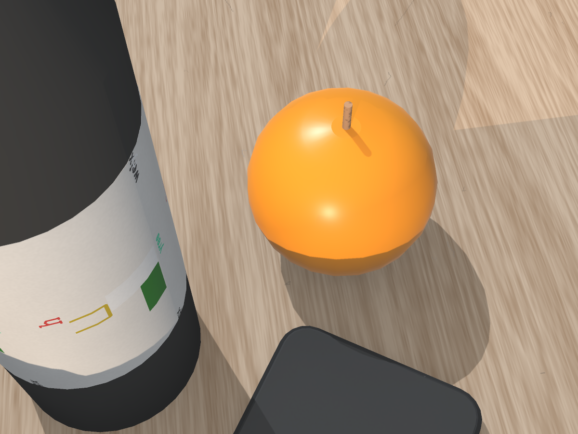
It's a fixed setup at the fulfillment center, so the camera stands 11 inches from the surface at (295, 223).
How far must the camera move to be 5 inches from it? That comes to 6 inches.
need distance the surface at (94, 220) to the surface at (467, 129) The vector from the surface at (94, 220) to the surface at (467, 129) has a length of 9 inches.
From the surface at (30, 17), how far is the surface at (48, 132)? The straight-line distance between the surface at (30, 17) and the surface at (48, 132) is 1 inch.
